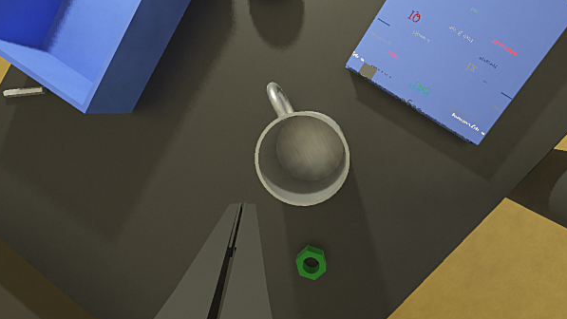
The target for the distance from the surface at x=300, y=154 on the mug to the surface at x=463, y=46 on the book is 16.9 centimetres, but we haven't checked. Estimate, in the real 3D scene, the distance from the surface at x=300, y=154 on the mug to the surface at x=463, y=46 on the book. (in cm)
approx 20 centimetres
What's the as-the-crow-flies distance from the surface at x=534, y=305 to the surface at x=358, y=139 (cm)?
I'd say 107 centimetres.
